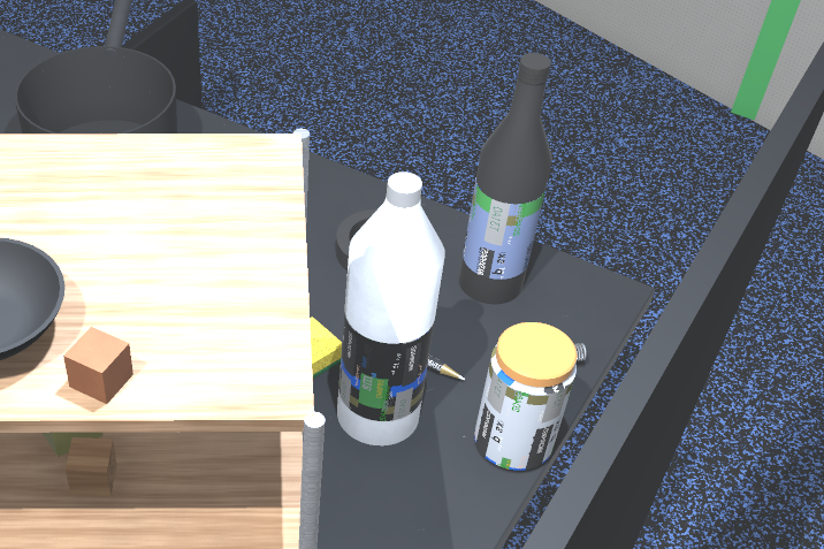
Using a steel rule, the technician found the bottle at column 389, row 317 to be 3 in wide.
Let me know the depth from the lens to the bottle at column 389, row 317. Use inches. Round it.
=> 37 in
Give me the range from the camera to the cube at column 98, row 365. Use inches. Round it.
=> 22 in
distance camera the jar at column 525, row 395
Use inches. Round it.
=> 38 in
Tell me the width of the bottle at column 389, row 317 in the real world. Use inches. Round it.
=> 3 in
